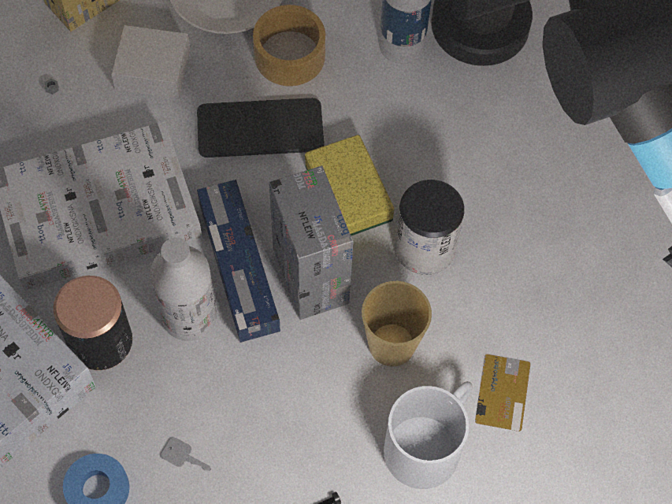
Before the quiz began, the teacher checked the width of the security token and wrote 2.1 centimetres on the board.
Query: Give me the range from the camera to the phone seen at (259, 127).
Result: Its depth is about 168.3 centimetres.
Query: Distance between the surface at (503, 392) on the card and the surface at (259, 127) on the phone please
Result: My estimate is 44.8 centimetres.
